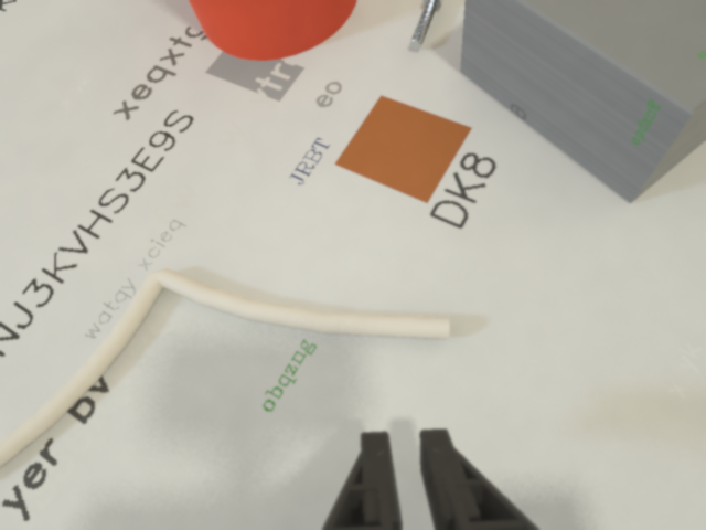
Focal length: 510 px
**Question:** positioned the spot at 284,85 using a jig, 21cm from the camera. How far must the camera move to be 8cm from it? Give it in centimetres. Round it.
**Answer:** 13cm

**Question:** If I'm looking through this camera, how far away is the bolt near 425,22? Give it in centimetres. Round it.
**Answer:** approx. 20cm

